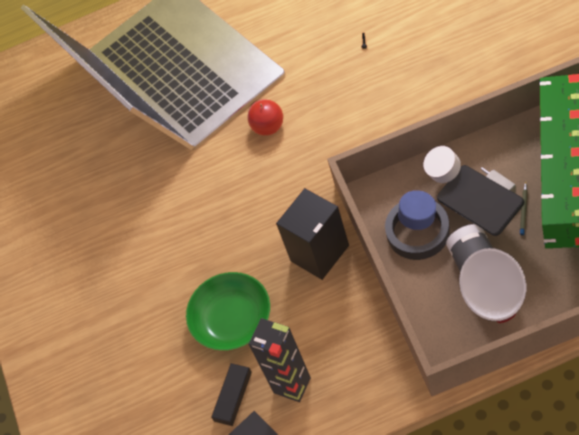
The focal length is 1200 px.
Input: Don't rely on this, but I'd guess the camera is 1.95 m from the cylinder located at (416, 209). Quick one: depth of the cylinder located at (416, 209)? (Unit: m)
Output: 1.81
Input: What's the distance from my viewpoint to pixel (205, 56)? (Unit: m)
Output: 2.1
